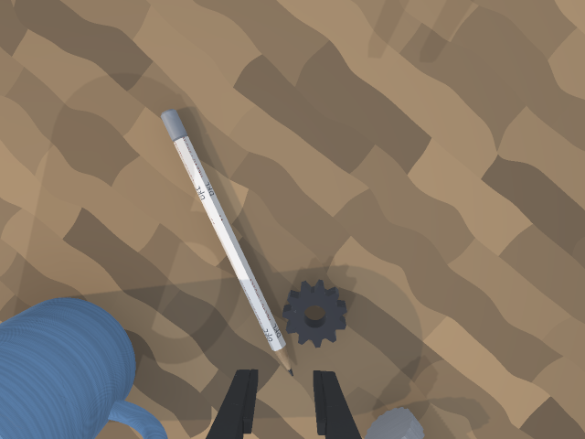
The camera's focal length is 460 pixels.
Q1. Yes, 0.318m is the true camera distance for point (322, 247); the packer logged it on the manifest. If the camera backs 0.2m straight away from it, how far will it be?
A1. 0.518m

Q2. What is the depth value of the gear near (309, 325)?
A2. 0.313m

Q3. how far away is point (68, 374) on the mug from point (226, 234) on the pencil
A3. 0.123m

